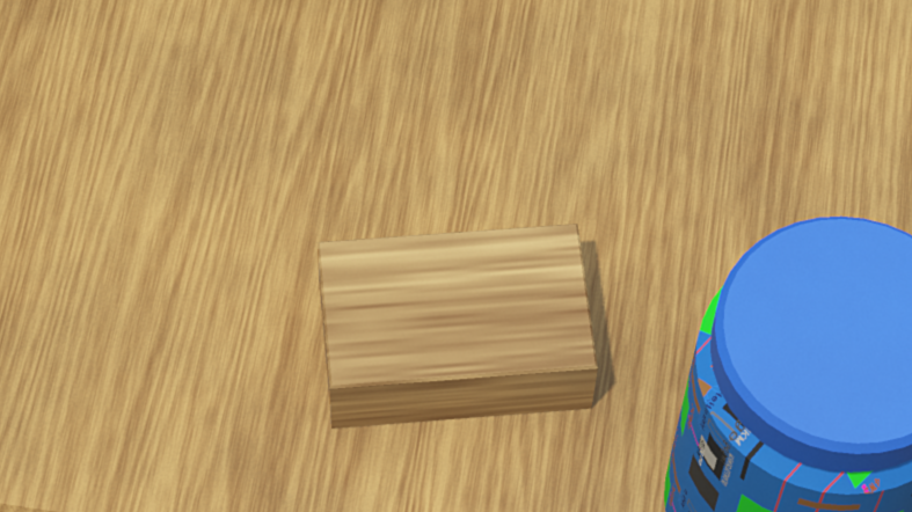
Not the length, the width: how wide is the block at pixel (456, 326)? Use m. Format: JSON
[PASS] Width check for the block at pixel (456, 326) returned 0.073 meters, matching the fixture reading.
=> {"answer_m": 0.073}
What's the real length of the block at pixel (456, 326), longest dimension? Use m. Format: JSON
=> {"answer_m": 0.103}
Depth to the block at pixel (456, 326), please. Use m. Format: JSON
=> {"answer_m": 1.002}
